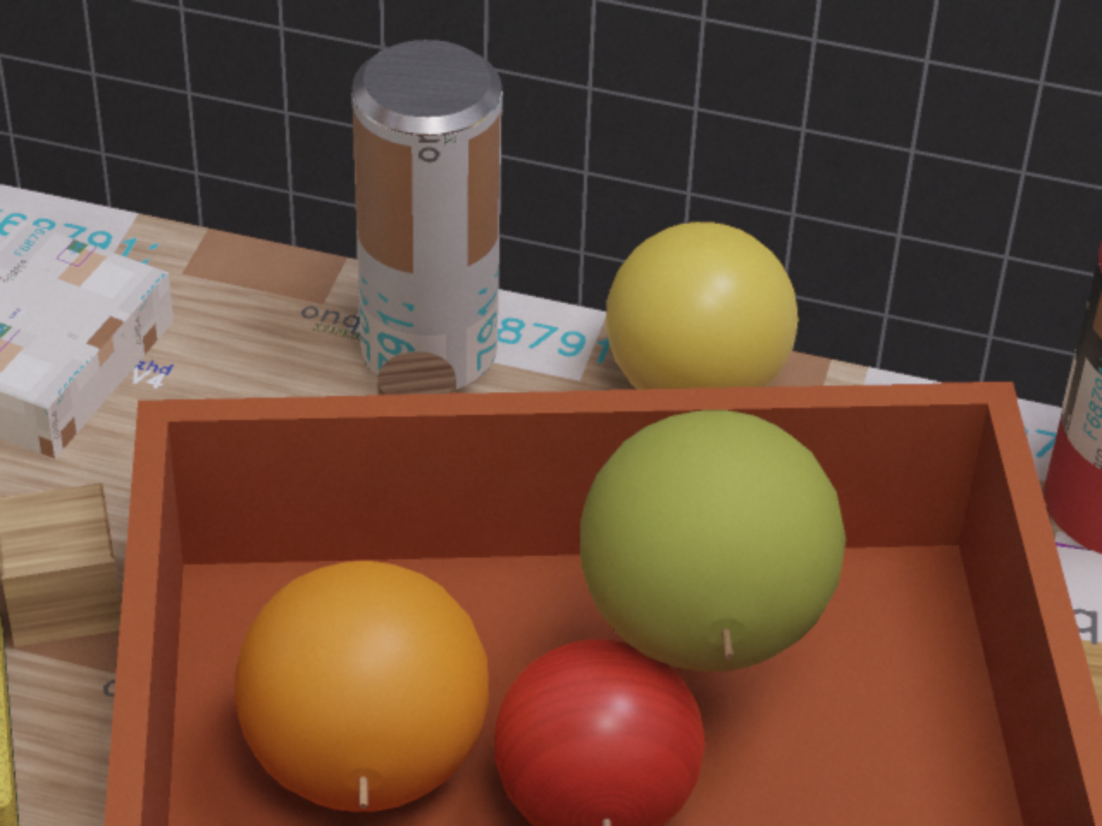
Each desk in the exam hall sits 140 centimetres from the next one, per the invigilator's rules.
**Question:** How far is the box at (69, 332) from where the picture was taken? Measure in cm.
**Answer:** 96.7 centimetres.

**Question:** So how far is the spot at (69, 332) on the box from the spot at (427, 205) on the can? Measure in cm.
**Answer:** 15.2 centimetres.

